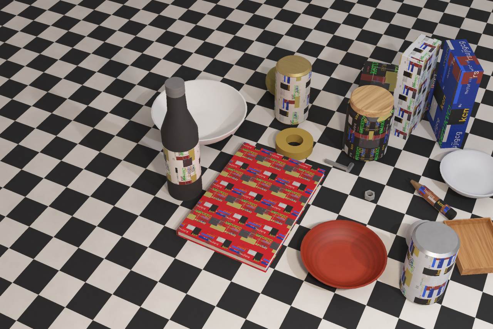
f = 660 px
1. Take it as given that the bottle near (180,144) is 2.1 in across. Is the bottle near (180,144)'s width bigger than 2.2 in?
no
